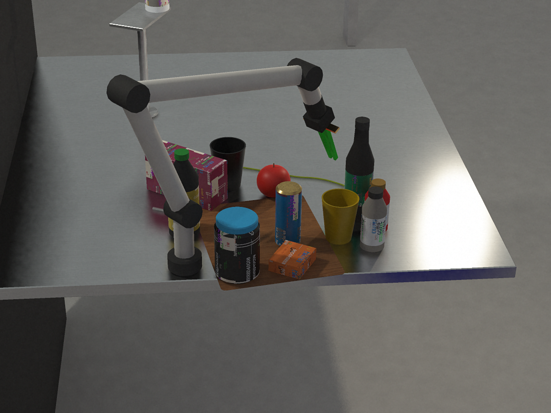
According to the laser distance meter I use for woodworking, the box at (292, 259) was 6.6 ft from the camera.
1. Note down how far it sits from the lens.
6.6 ft
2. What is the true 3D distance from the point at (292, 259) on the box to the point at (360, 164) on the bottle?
0.8 ft
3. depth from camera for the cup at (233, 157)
7.3 ft
